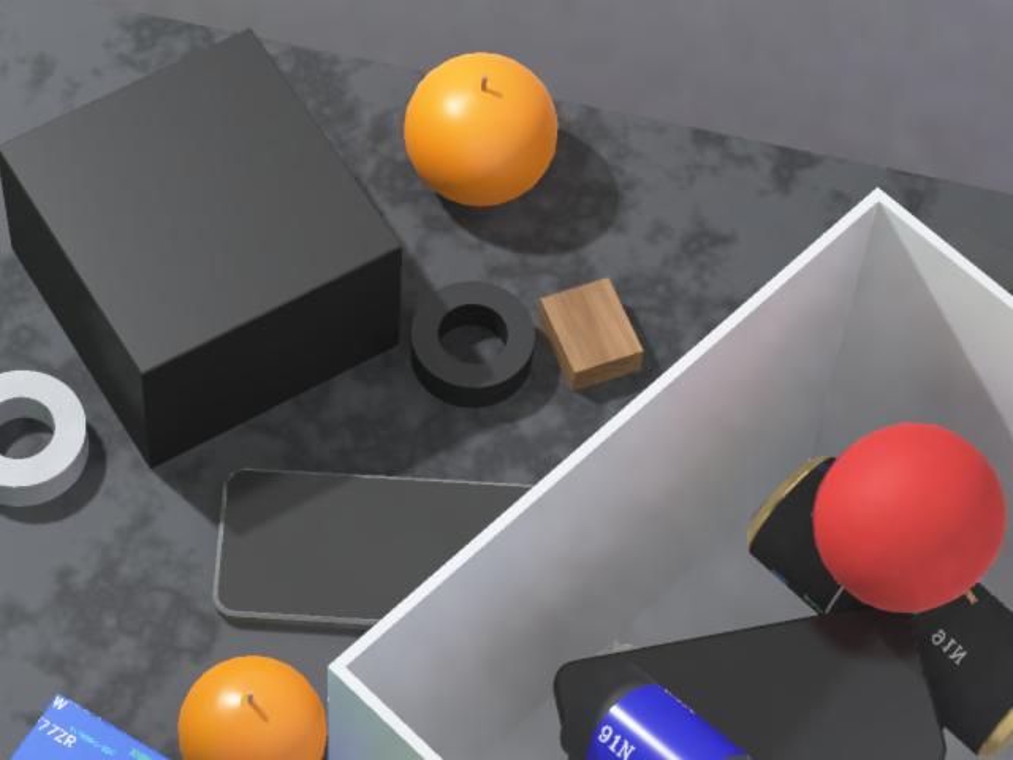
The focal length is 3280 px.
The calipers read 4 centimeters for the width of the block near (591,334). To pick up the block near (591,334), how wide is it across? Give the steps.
Physical size ≈ 4.0 cm (your figure)
There's nothing to calculate: the width is 4.0 cm.
